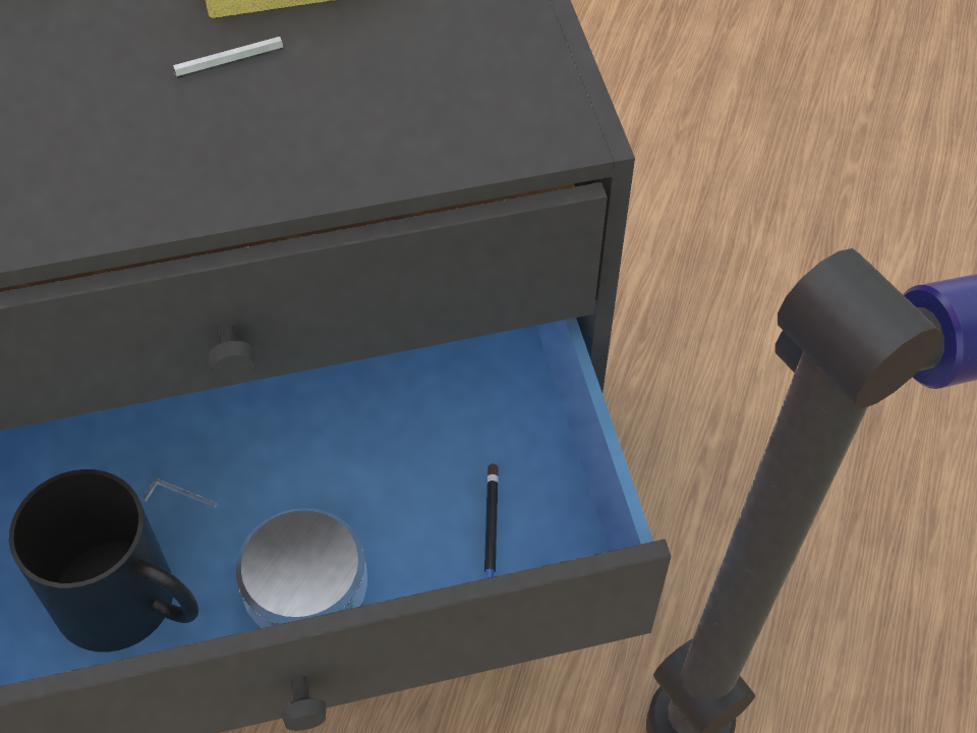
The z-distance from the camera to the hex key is 956 mm.
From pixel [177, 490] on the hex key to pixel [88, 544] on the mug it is 71 mm.
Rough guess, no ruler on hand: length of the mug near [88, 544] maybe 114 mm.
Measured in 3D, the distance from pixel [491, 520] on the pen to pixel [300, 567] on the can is 137 mm.
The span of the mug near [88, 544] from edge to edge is 78 mm.
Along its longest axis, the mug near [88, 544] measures 124 mm.
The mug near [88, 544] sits 923 mm from the camera.
